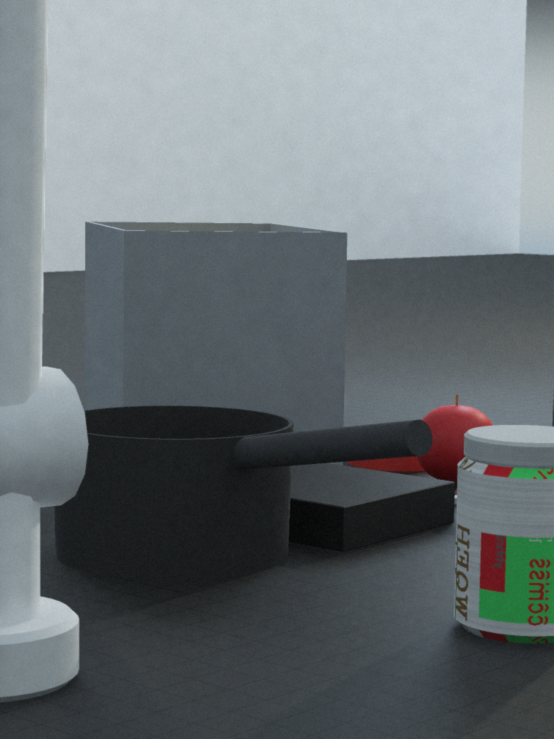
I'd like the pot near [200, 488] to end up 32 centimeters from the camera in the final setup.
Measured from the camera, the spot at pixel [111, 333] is 157 centimeters away.
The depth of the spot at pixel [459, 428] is 149 centimeters.
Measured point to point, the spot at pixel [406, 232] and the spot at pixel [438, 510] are 477 centimeters apart.
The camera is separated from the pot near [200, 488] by 113 centimeters.
